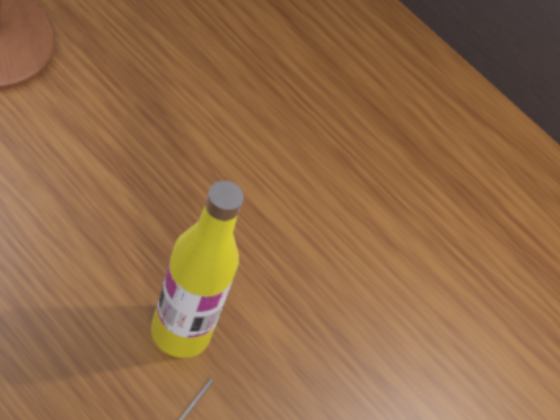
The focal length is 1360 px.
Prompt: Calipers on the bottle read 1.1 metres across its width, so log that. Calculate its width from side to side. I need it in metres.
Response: It looks closer to 0.06 metres, so I'd double-check that 1.1 metres.

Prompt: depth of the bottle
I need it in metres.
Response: Approximately 1.21 metres.

